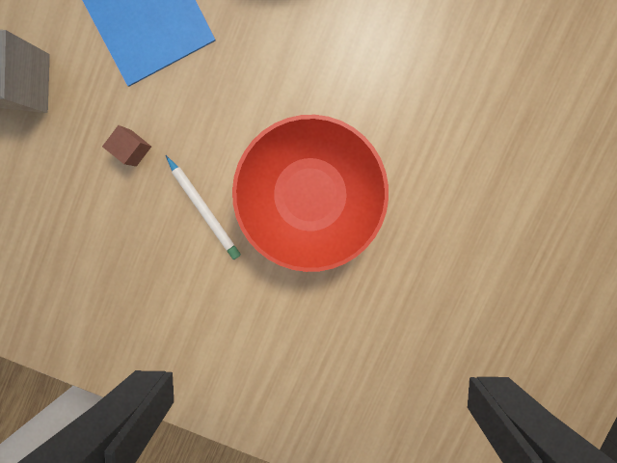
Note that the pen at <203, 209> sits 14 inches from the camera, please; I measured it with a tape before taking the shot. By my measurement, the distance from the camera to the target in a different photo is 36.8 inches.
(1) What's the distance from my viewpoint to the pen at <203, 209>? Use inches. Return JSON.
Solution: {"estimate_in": 14}
